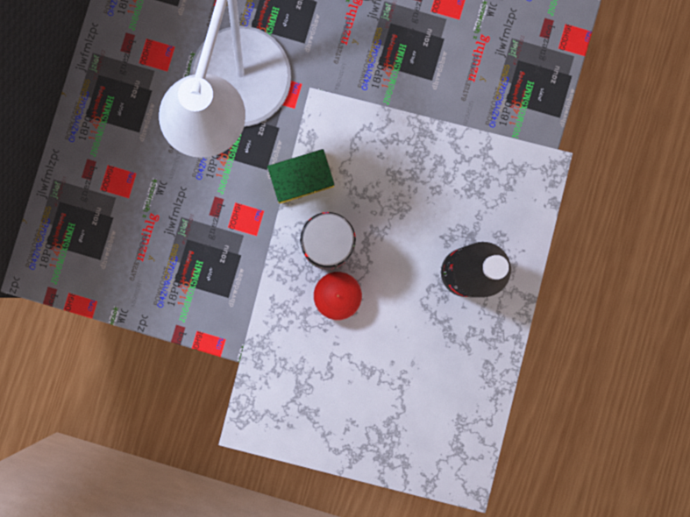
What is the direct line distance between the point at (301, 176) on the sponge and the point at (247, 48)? 0.22 m
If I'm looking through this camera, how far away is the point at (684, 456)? 2.51 m
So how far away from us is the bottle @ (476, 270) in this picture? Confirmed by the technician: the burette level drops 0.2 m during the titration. 1.44 m
